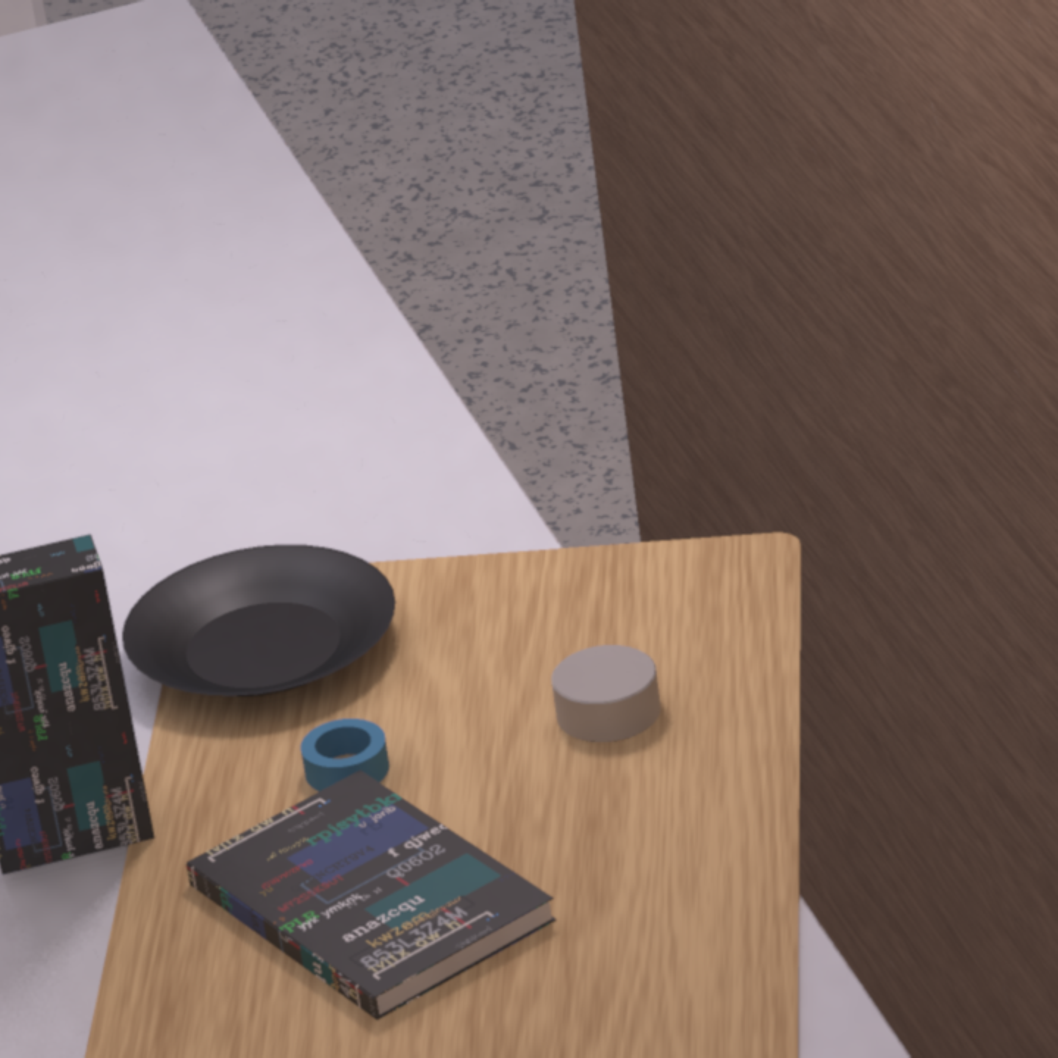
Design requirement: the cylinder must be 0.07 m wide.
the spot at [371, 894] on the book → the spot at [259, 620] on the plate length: 0.31 m
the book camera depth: 2.56 m
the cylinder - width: 0.06 m
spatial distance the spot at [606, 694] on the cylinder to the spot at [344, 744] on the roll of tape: 0.15 m
